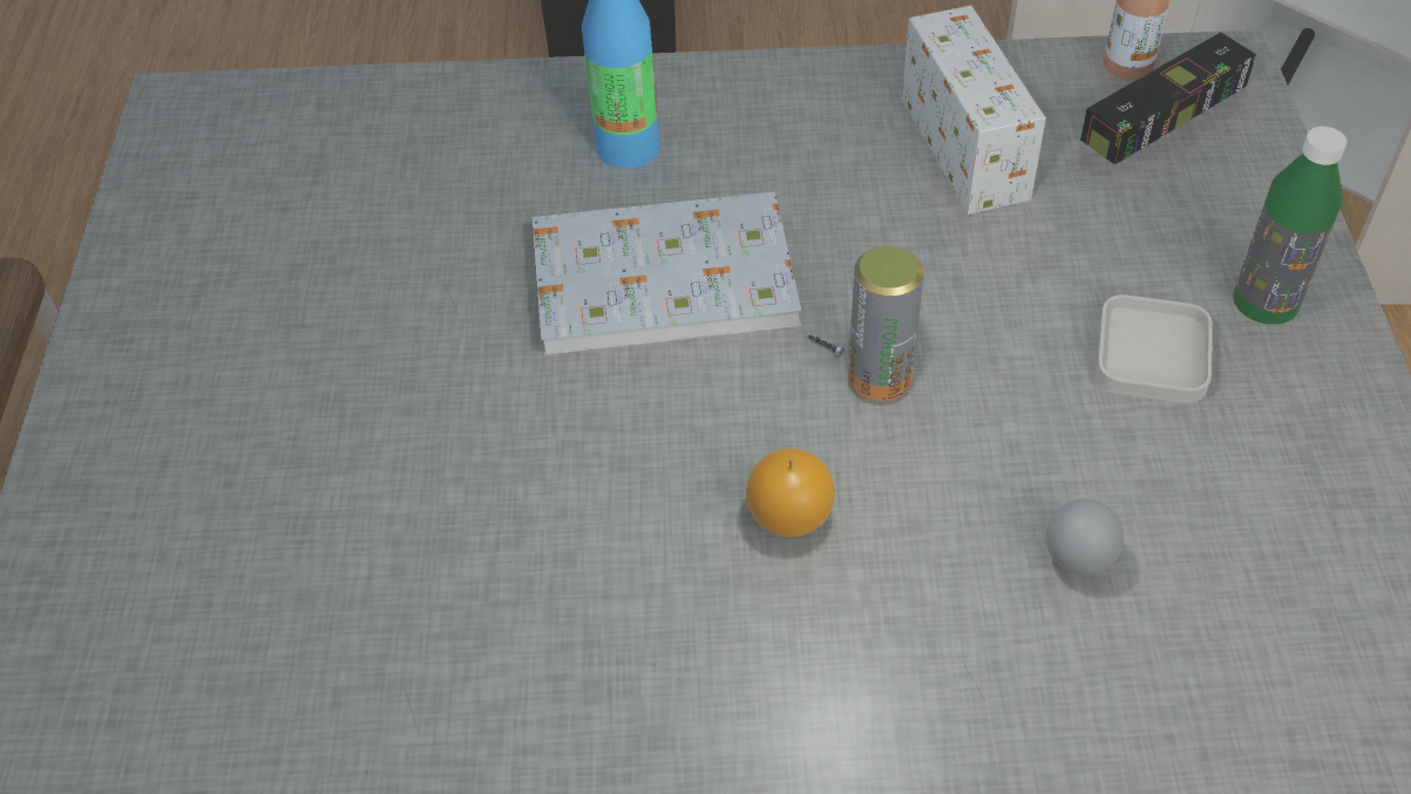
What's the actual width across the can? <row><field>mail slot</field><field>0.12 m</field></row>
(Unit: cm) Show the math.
Distance from the camera ≈ 114.8 cm
Endpoints: (851, 322), (917, 326)
Size in pixels = sqrt((917 - 851)^2 + (326 - 322)^2) = 66 px
Focal length ≈ 1480 px
Actual size = distance from the camera * size in pixels / focal length = 114.8 * 66 / 1480 = 5.1 cm
